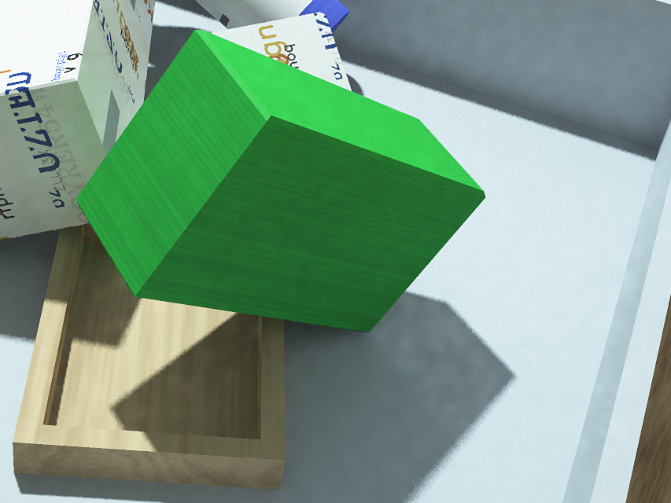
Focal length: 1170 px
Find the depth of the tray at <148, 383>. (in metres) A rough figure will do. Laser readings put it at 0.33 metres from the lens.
From what you told me, 0.33 metres.
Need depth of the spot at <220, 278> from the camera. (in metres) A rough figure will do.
It's 0.3 metres away.
